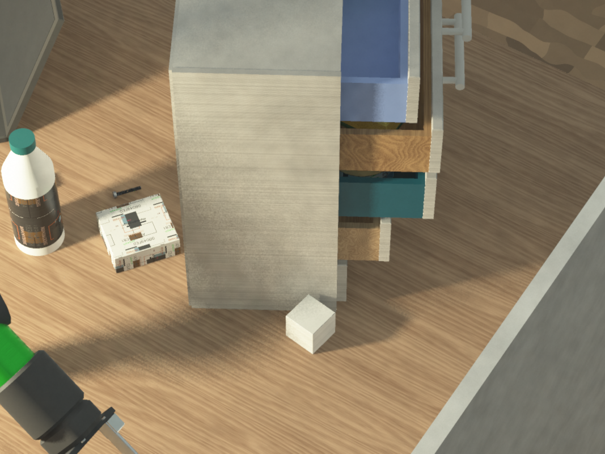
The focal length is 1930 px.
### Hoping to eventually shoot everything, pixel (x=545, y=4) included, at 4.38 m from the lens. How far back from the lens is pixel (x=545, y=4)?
Roughly 3.72 m from the viewpoint.

